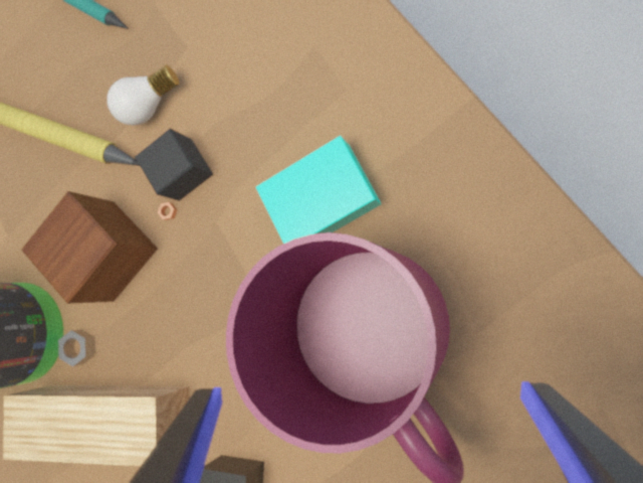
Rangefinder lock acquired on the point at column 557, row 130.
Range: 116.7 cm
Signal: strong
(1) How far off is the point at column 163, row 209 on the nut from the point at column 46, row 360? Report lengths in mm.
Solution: Straight line: 138 millimetres.
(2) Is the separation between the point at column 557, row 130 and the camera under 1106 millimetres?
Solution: no
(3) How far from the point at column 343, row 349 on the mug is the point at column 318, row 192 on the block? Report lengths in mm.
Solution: Straight line: 100 millimetres.
